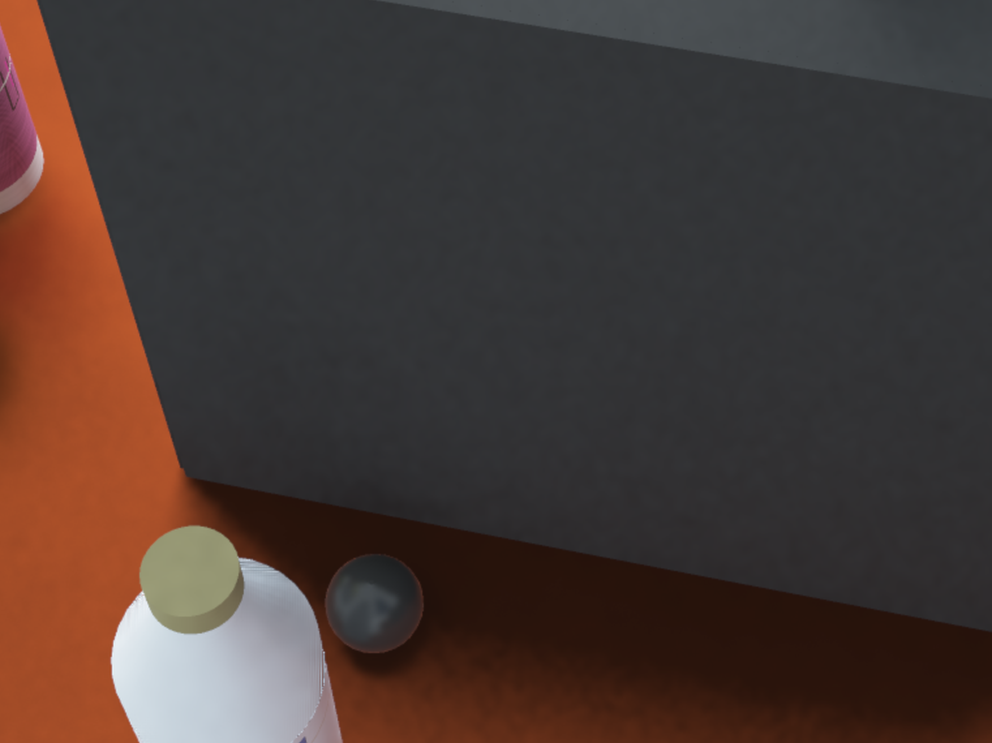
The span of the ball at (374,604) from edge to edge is 3.9 centimetres.
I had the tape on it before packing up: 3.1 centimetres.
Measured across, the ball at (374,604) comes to 3.1 centimetres.
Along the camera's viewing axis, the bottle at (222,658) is 45.7 centimetres out.
